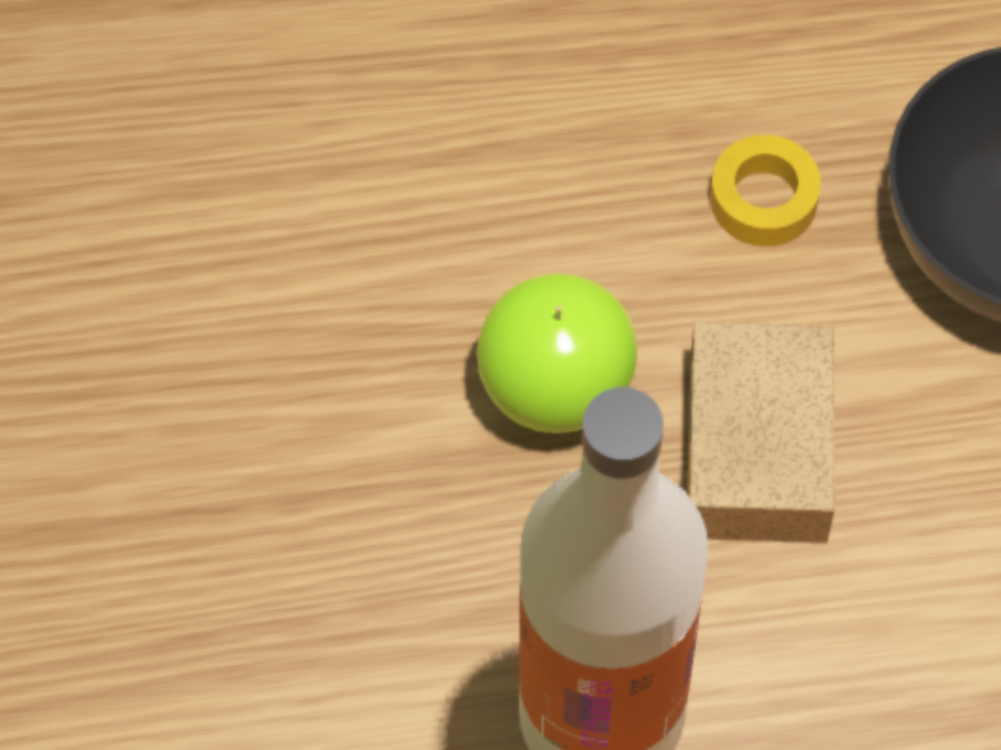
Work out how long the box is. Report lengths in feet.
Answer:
About 0.3 feet.
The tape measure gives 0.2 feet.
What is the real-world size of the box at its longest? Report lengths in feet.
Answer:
0.2 feet.
